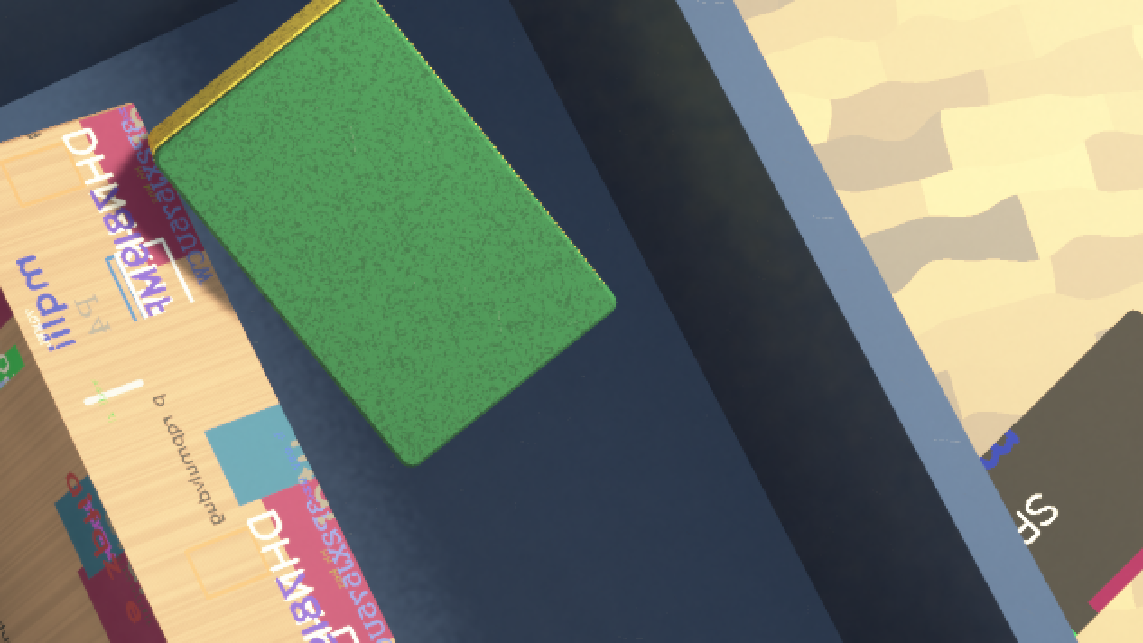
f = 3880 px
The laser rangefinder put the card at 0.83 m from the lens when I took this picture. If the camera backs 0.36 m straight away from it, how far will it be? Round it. 1.19 m
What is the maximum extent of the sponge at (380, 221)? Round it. 0.08 m
